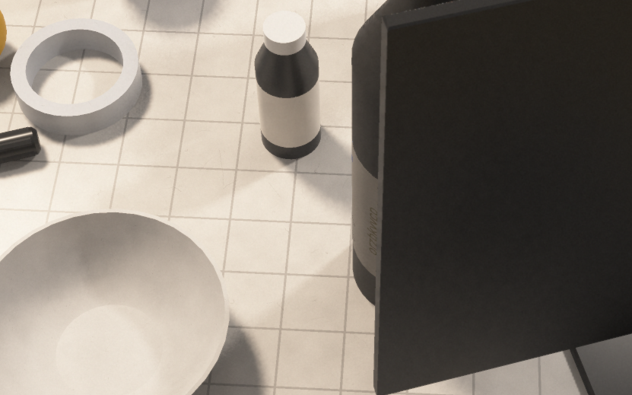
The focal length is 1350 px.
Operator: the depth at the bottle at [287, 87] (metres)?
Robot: 0.963
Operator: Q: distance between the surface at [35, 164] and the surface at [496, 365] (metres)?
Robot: 0.414
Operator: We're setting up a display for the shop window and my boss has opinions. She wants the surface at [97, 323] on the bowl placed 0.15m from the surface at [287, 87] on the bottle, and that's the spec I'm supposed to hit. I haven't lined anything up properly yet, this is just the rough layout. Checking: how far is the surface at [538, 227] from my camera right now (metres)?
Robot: 0.69
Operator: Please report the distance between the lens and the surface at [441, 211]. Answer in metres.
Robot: 0.654
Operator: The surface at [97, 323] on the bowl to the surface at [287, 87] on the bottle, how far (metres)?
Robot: 0.213
